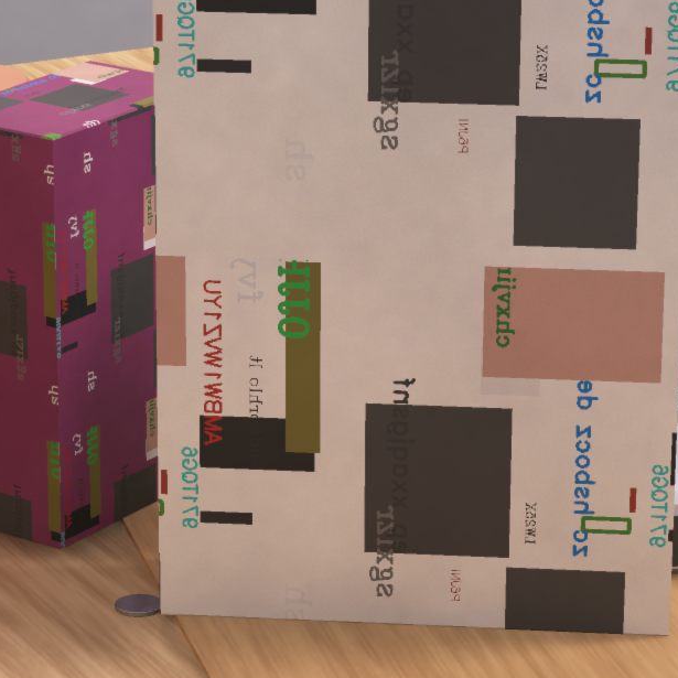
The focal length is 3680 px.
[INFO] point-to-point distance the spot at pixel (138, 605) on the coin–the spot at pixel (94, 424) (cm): 9
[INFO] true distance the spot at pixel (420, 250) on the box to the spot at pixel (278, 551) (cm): 13
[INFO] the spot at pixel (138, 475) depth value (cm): 149
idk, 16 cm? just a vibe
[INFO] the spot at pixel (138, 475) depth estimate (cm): 149
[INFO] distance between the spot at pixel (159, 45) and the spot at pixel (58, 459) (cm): 20
